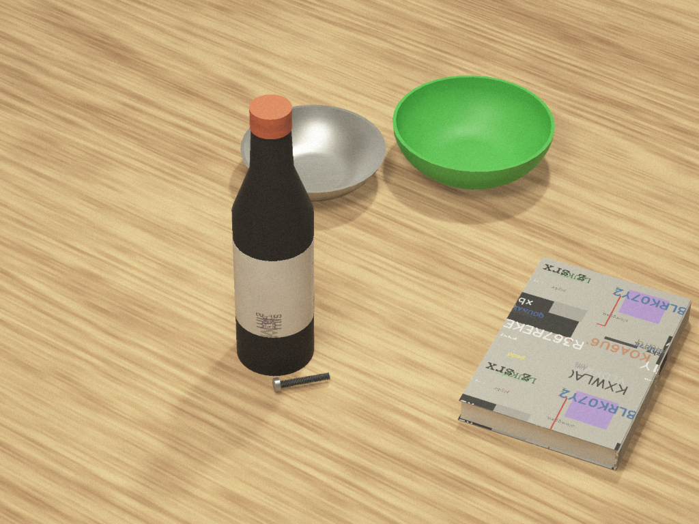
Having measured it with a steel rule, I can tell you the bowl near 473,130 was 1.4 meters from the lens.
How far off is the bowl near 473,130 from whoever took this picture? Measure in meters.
1.4
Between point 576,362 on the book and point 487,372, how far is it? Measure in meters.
0.06
